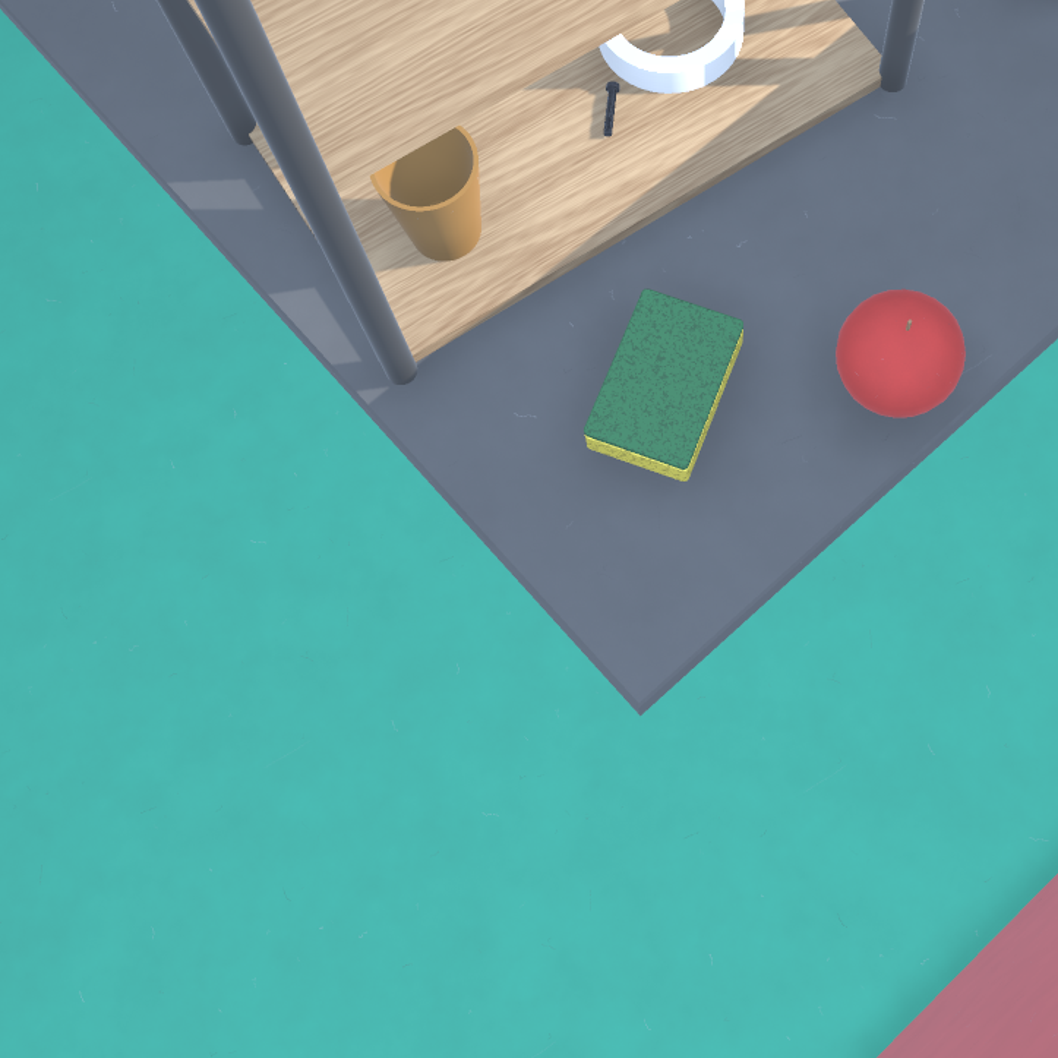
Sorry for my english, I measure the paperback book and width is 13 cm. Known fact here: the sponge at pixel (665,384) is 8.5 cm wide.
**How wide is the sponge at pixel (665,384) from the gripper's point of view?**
8.5 cm

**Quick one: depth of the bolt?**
121 cm

